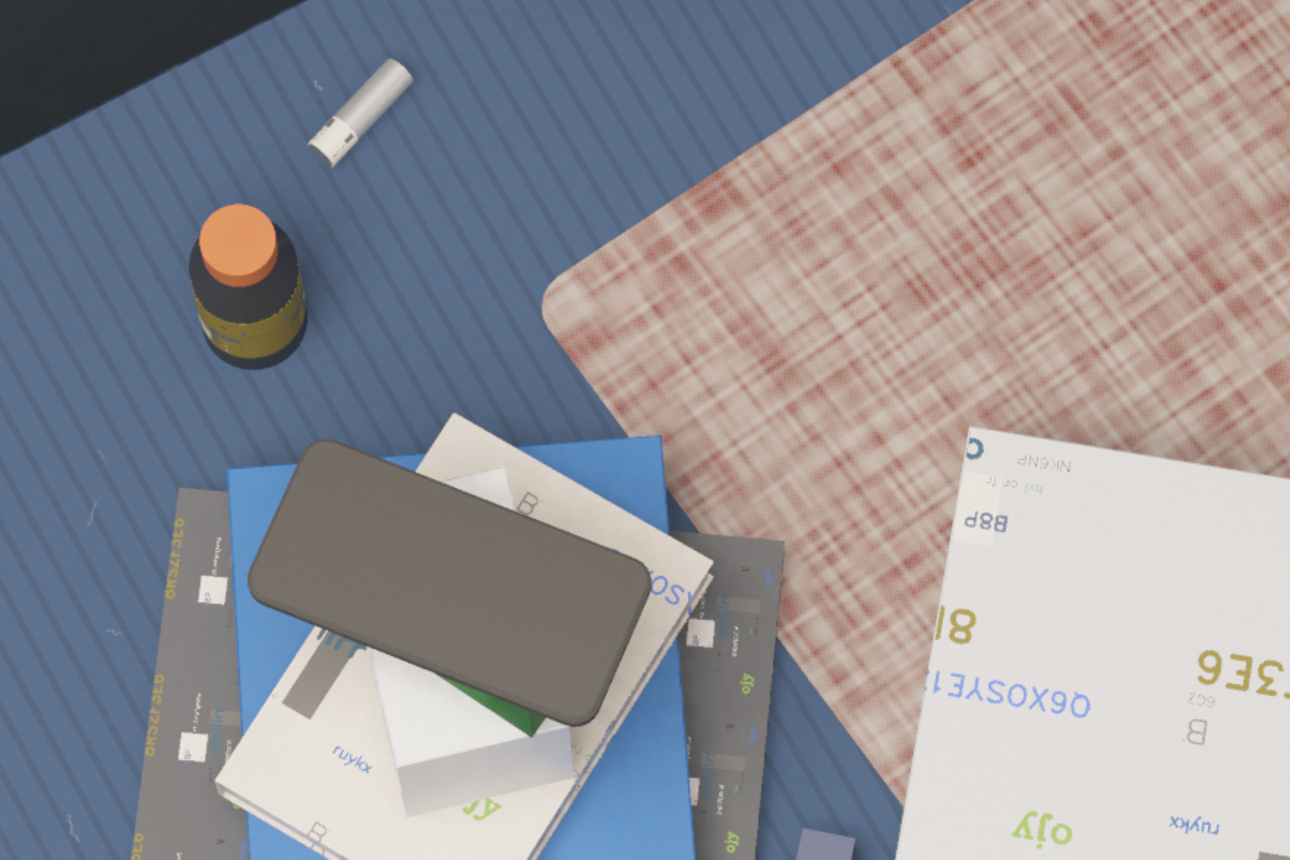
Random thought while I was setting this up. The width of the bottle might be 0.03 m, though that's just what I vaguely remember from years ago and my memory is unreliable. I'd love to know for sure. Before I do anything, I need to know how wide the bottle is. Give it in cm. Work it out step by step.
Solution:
Depth ≈ 258.1 cm
Endpoints: (194, 298), (299, 275)
Size in the image = √((299 - 194)² + (298 - 275)²) = 107 px
Focal length ≈ 6470 px
True size = depth × size in the image / focal length = 258.1 × 107 / 6470 = 4.3 cm
